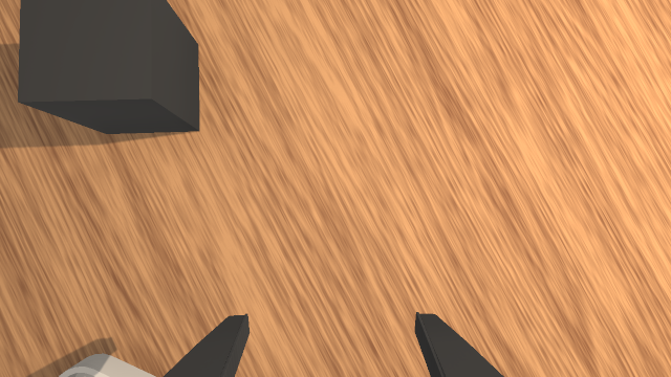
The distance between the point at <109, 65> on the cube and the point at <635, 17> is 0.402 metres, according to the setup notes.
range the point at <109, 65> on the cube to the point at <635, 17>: 0.402 metres
